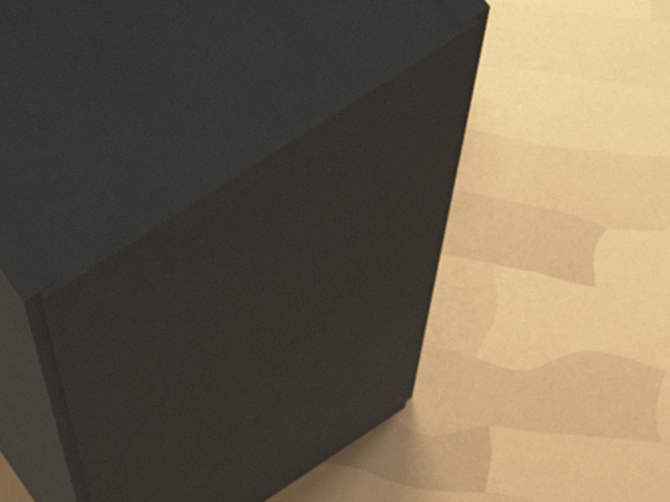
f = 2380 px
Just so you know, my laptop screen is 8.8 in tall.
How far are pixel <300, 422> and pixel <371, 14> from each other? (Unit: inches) 18.7 in
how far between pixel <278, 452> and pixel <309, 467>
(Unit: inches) 3.7 in
